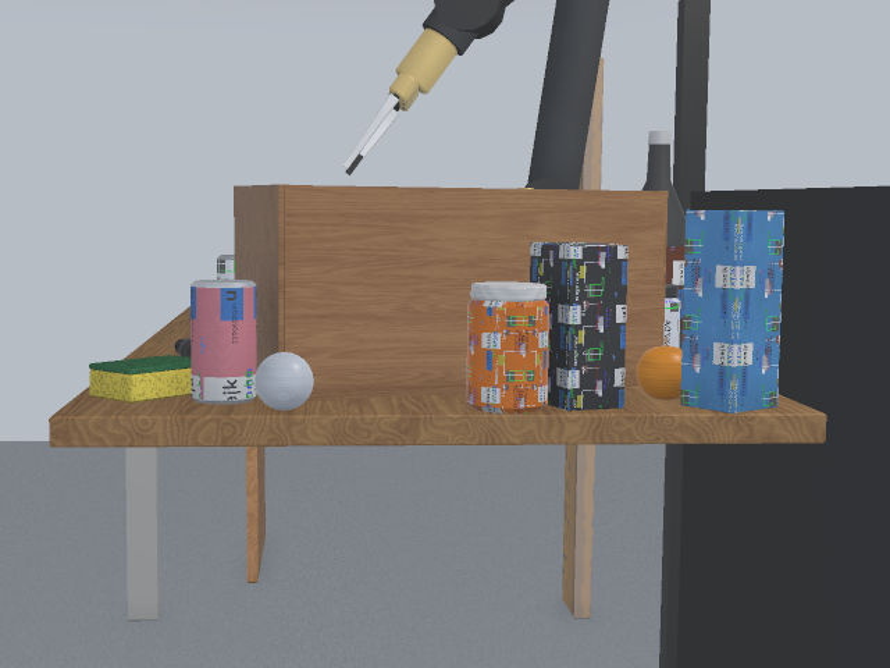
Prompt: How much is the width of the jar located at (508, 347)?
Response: 8 centimetres

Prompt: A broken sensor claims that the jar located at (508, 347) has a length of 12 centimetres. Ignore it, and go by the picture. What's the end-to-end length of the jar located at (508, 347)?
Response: 13 centimetres

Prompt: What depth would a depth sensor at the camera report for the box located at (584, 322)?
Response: 130 centimetres

